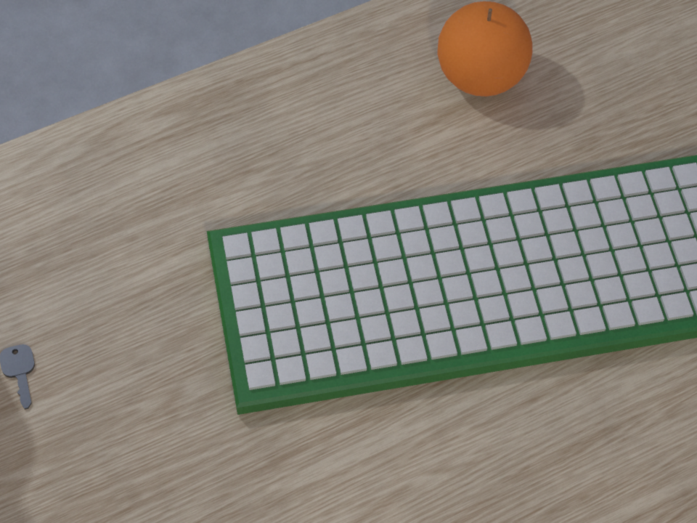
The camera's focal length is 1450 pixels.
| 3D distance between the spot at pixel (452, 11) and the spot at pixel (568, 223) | 21 cm |
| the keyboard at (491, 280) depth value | 93 cm |
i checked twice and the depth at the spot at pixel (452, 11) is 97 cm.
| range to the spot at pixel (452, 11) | 97 cm |
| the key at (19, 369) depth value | 82 cm |
